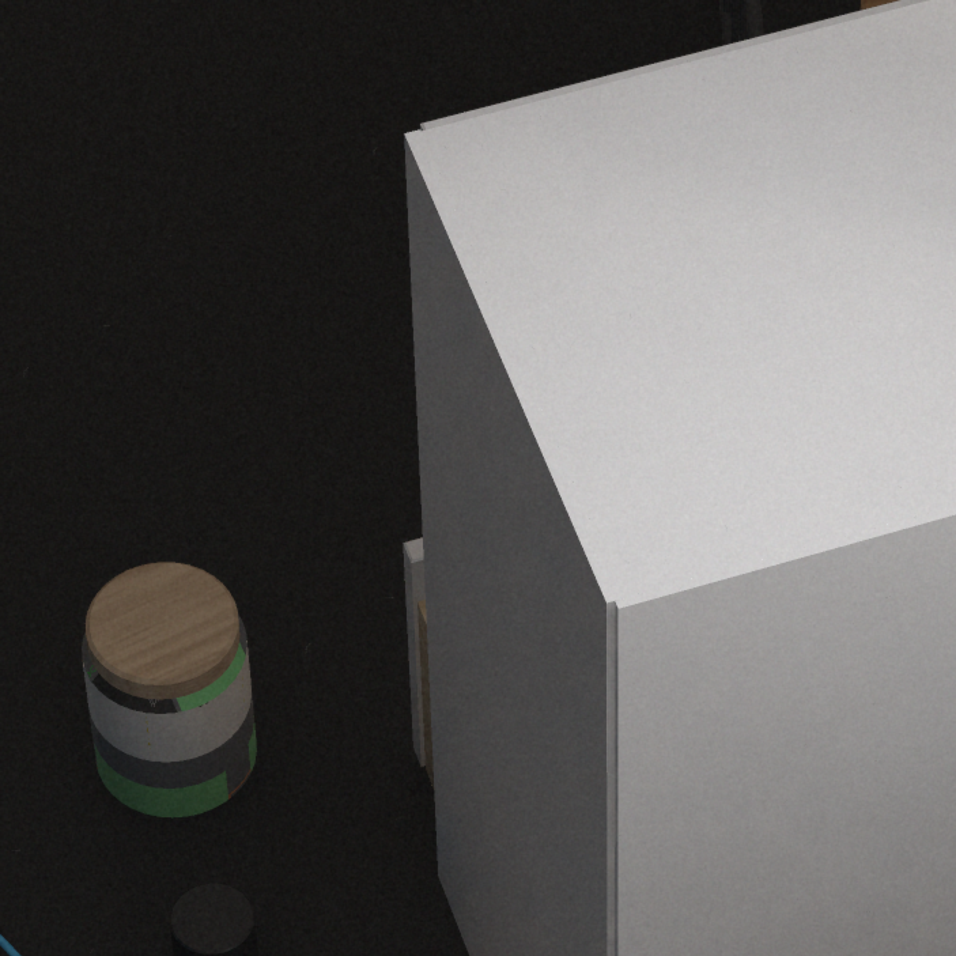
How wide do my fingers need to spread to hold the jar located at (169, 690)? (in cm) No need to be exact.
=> Maybe 7 cm.
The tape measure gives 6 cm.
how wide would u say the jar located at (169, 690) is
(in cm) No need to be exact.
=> Using the given value, 6 cm.
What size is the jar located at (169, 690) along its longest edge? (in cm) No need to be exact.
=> 10 cm.
